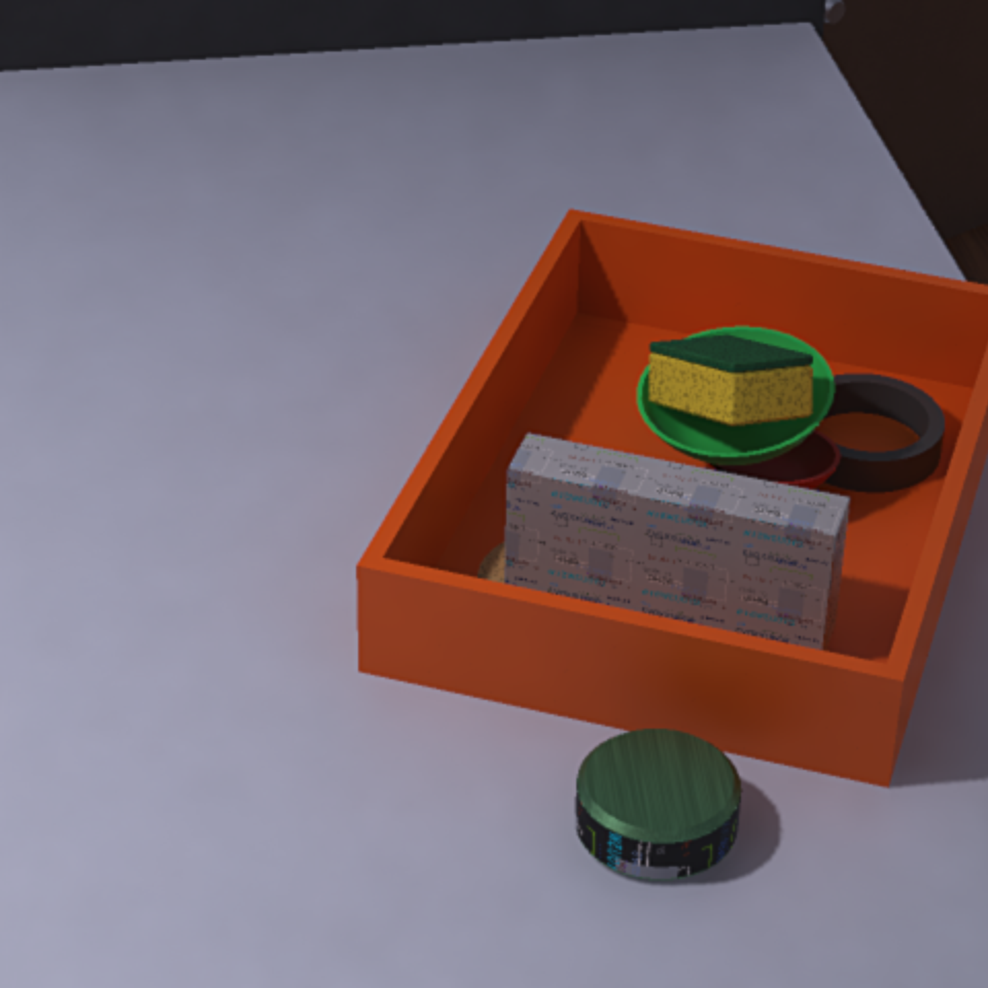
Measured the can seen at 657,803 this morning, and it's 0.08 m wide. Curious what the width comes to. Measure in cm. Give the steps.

Actual size = 8.0 cm (as stated)
There's nothing to calculate: the width is 8.0 cm.
